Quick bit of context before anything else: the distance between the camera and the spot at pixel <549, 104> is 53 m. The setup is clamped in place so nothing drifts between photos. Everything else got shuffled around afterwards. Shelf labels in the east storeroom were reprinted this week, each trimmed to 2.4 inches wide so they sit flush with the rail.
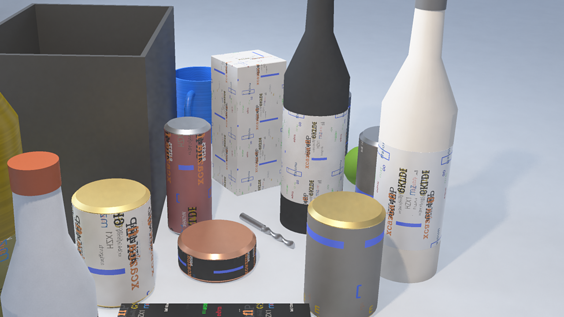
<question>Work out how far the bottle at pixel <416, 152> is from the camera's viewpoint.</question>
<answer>~26.5 inches</answer>
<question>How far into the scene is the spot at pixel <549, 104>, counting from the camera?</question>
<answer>About 52.6 inches, going by the photo. Is 53 m a typo?</answer>
